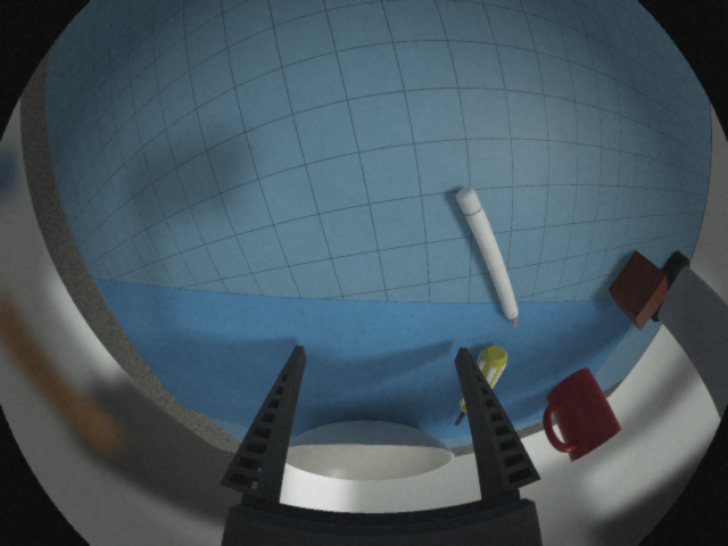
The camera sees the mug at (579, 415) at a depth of 14.7 cm.
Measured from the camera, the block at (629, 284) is 10.4 cm away.
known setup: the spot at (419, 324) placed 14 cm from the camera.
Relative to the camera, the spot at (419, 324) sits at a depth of 14 cm.
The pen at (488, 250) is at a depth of 10.4 cm.
